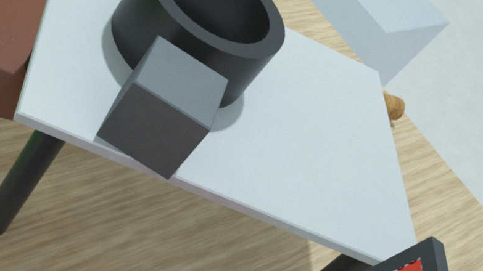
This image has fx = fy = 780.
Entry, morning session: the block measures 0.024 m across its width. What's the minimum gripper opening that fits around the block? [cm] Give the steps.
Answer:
Real size = 2.4 cm (as stated)
Answer: 2.4 cm
